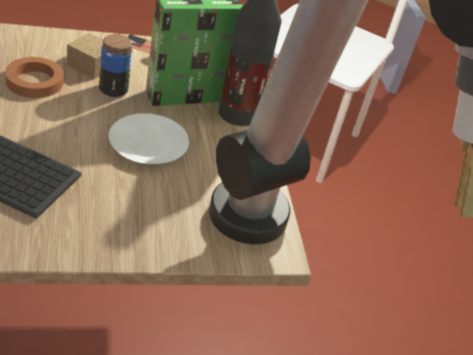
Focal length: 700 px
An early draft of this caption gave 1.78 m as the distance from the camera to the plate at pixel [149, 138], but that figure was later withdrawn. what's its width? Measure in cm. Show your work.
Distance from the camera ~ 135.4 cm
Edge pixels: (109, 133), (187, 143)
Span in the image = sqrt((187 - 109)**2 + (143 - 133)**2) = 79 px
Real span = distance from the camera * span in the image / focal length = 135.4 * 79 / 700 = 15.3 cm
